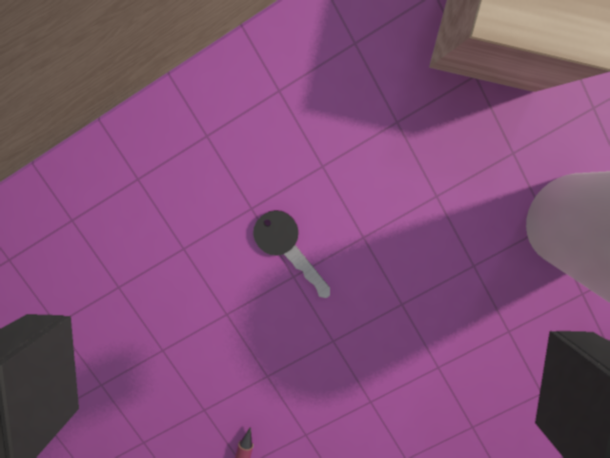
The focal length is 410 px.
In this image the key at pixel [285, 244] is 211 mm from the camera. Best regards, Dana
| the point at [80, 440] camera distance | 239 mm |
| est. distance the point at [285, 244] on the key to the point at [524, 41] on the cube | 133 mm |
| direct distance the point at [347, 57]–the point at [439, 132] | 58 mm |
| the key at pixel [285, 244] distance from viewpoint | 211 mm |
